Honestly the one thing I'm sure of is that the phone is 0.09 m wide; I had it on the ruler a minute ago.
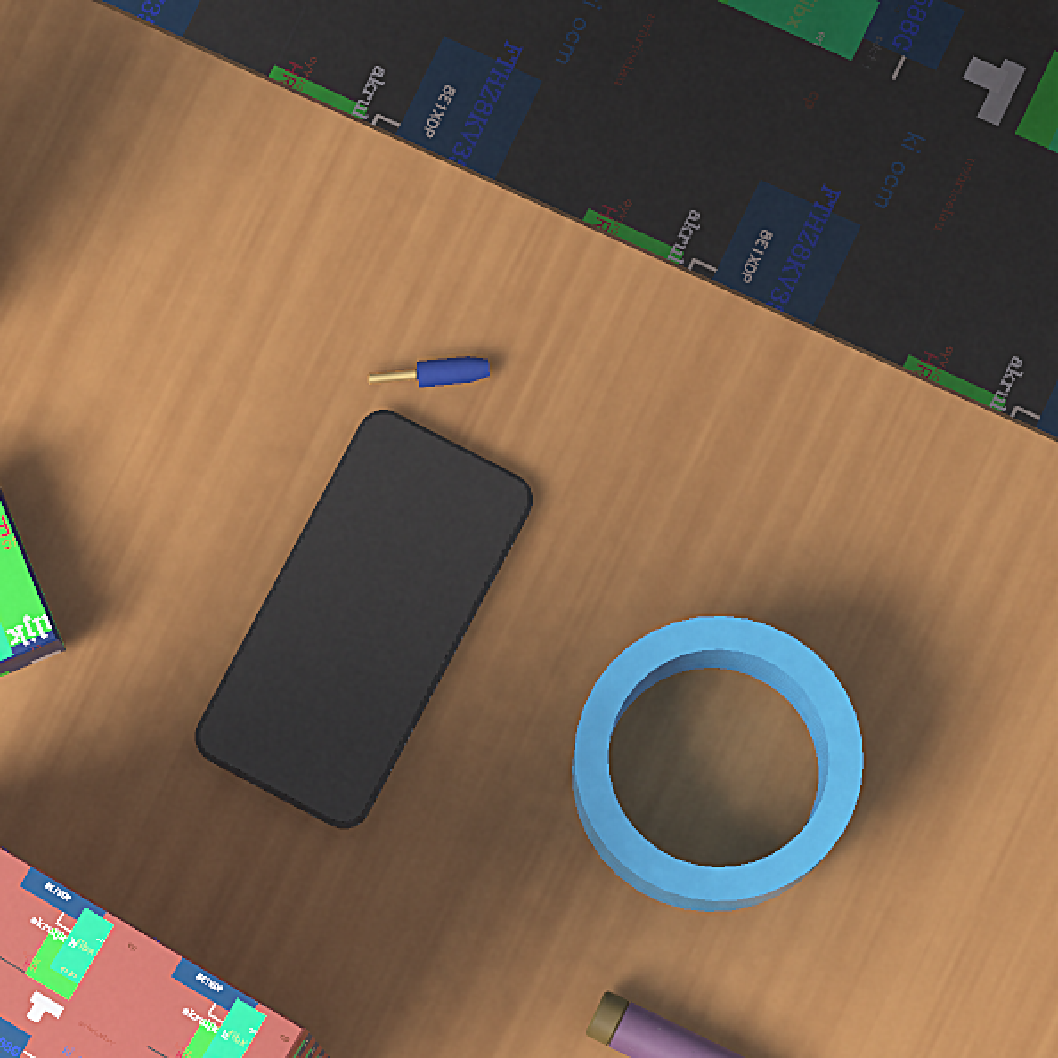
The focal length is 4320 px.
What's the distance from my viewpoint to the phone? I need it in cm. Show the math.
Physical span ≈ 9.0 cm (given)
Endpoints: (280, 573), (448, 664)
Apparent span = √((448 - 280)² + (664 - 573)²) = 191 px
Depth = focal length · physical span / apparent span = 4320 · 9.0 / 191 = 203.6 cm
